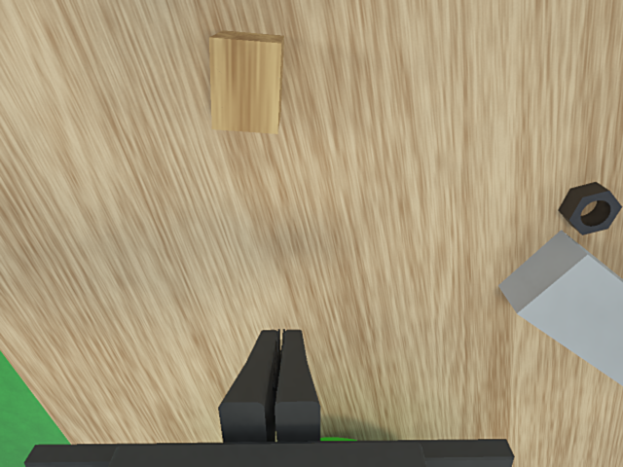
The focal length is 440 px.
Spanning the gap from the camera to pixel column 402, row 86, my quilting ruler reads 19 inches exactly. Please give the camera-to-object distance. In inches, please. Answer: 19 inches from the camera.
